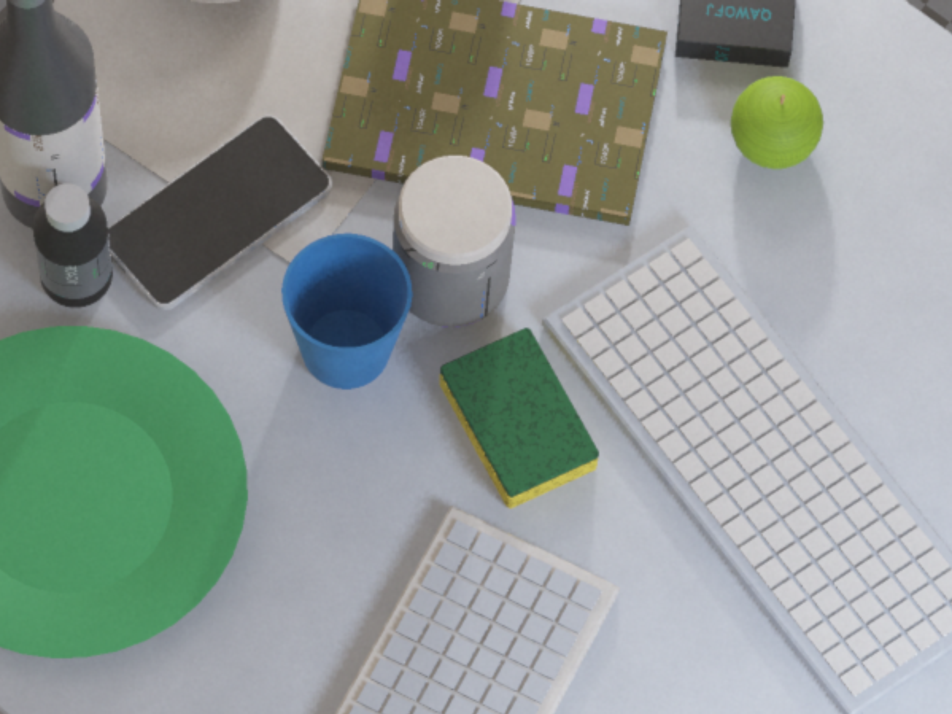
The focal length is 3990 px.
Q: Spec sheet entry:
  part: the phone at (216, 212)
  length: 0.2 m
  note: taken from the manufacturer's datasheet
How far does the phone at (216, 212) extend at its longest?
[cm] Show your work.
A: Physical span: about 20.0 cm (your figure)
So the length is 20.0 cm.
